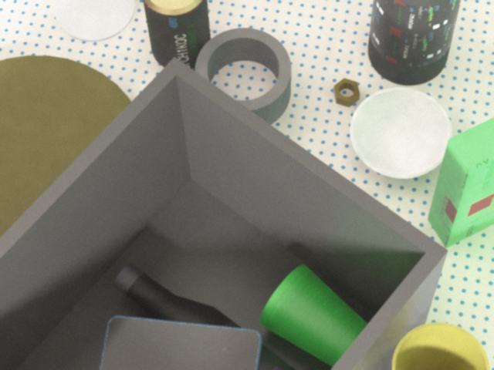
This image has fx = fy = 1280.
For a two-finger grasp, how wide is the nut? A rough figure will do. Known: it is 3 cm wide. 3 cm wide.
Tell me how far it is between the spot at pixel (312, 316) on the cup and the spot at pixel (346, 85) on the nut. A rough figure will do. 33 cm
